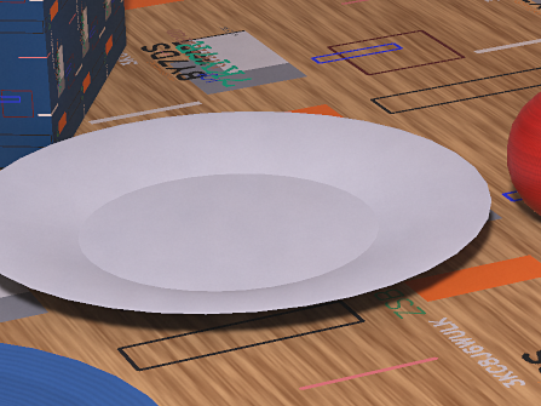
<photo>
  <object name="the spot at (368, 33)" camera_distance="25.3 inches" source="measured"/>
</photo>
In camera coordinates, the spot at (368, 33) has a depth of 25.3 inches.
